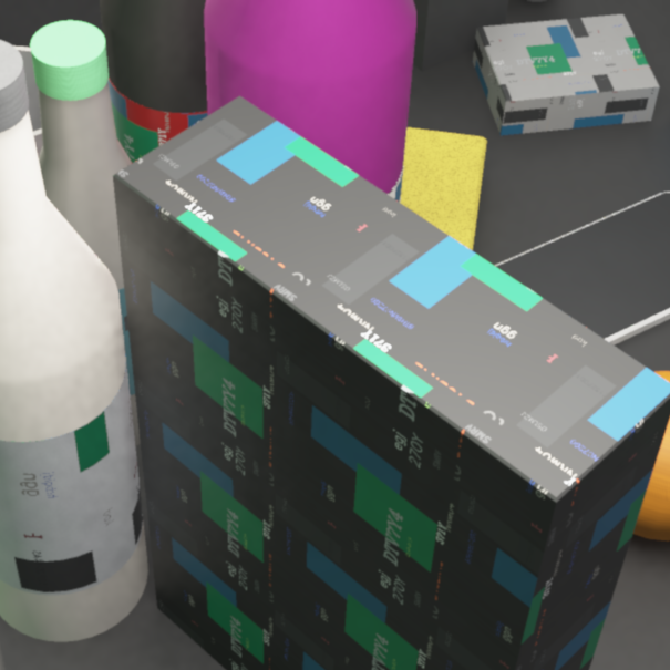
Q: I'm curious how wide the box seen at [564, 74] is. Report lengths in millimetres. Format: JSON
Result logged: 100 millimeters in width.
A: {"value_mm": 100}
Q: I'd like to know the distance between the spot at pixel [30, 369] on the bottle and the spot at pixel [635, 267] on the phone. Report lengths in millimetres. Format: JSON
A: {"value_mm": 405}
